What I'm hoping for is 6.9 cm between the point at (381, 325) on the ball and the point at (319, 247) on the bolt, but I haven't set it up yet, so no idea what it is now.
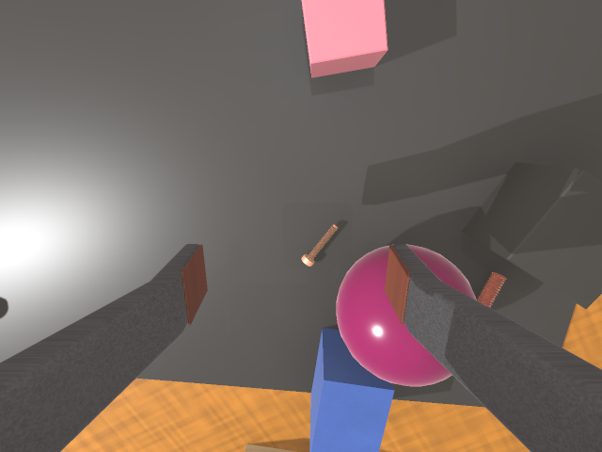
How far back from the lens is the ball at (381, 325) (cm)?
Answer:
12.9 cm
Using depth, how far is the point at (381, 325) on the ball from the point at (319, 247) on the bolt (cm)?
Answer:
6.3 cm
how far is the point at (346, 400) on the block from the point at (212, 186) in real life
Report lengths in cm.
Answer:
13.4 cm
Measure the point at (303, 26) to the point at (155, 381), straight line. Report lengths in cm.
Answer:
24 cm
